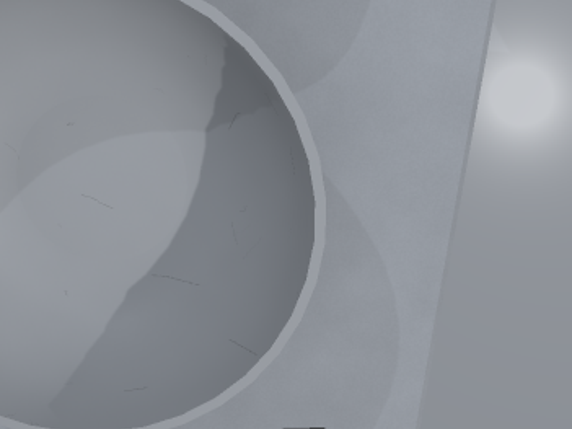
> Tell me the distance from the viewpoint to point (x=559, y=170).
999 mm
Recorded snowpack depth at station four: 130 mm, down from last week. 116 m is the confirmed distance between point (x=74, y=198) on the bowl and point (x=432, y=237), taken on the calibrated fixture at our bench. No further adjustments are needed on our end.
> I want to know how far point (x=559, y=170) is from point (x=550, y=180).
14 mm
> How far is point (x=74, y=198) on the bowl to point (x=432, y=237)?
It looks closer to 116 mm, so I'd double-check that 116 m.
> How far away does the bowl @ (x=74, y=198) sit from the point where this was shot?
290 mm
